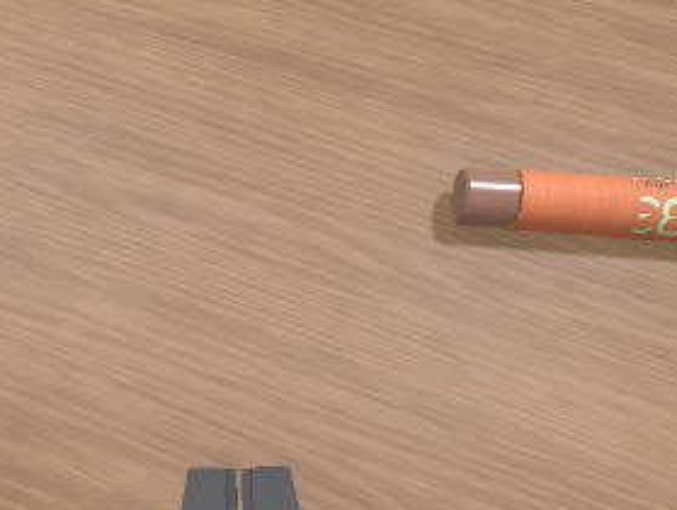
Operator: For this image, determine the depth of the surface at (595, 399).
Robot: around 18.4cm
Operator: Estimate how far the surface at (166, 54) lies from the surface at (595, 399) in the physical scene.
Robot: around 16.1cm
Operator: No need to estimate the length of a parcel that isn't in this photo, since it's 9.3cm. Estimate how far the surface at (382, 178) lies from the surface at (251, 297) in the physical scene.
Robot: around 5.4cm
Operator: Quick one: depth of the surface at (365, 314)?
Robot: around 18.6cm
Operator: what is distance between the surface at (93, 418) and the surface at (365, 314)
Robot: around 7.8cm
